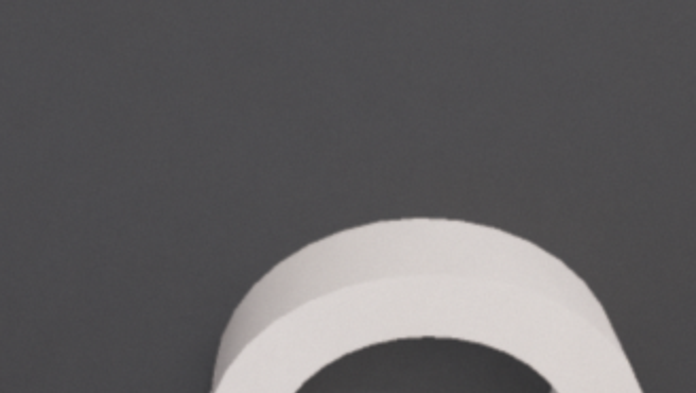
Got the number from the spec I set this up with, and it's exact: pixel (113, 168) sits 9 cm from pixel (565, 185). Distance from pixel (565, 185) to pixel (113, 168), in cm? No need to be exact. 9
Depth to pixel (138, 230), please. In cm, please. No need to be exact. 18
